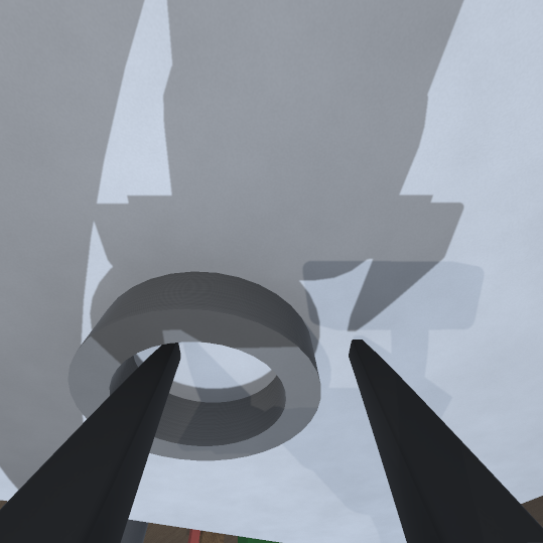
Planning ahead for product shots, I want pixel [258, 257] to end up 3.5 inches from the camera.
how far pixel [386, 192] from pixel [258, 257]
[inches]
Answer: Somewhere around 2.1 inches.
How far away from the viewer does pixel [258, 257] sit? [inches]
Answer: Estimated at 4.4 inches.
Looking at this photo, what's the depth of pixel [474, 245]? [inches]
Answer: About 4.4 inches from the camera.
